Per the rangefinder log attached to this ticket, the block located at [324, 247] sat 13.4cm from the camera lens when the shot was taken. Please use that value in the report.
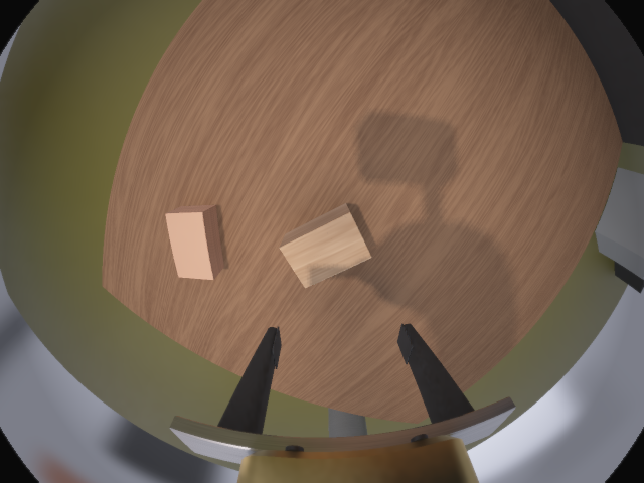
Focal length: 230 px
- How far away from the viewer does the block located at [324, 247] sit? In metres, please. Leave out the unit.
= 0.134
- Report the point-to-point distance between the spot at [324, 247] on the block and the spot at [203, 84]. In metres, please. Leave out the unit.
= 0.14
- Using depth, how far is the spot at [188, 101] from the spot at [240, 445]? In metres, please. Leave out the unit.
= 0.184
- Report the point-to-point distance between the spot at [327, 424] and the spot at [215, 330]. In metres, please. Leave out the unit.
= 1.404
